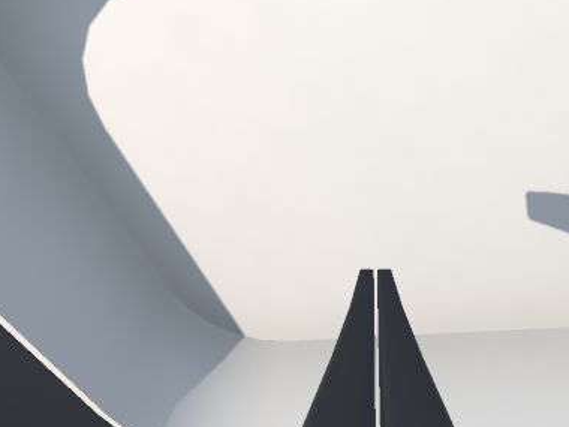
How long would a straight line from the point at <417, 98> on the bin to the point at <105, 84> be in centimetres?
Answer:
roughly 11.2 cm
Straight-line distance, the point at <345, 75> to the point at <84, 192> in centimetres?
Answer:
I get 12.5 cm.
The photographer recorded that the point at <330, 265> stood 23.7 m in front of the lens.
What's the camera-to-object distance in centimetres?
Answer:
About 23.7 cm, going by the photo. Is 23.7 m a typo?
